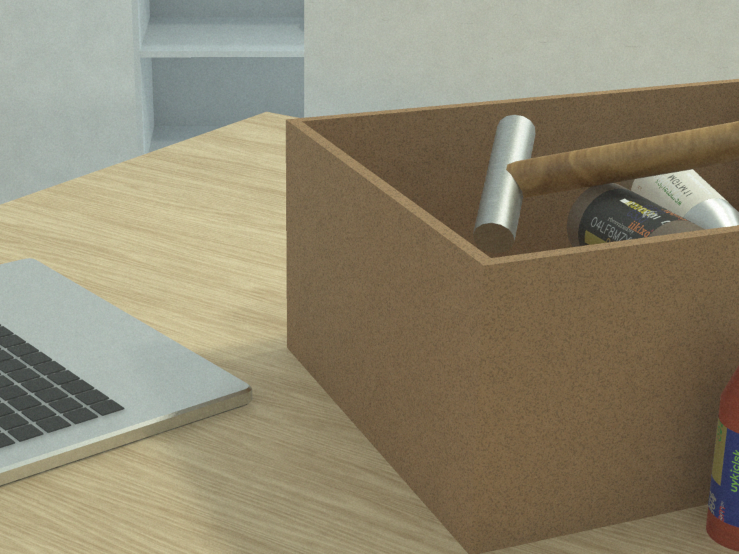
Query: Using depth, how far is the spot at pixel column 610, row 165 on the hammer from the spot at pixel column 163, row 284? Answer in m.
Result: Roughly 0.403 m
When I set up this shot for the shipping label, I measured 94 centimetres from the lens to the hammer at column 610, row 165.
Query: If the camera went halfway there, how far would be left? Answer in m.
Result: 0.47 m
